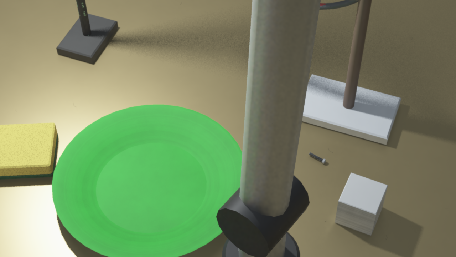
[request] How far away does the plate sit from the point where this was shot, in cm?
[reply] 99.4 cm.
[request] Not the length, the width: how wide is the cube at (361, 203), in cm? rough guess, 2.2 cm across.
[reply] About 4.9 cm.
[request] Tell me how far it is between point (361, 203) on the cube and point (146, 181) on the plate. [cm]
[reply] Roughly 26.8 cm.
